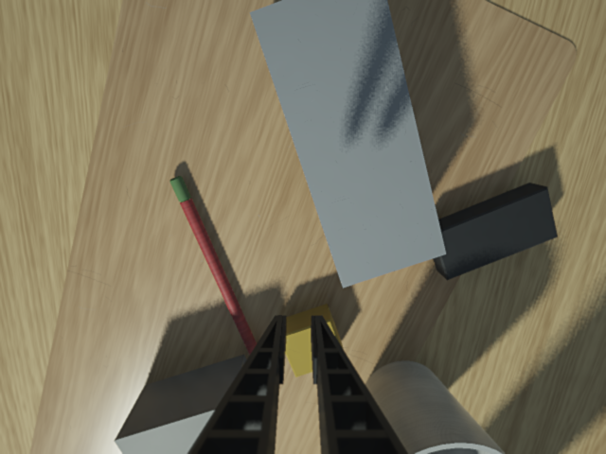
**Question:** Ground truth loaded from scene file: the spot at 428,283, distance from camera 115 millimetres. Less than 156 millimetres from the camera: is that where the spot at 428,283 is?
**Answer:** Yes

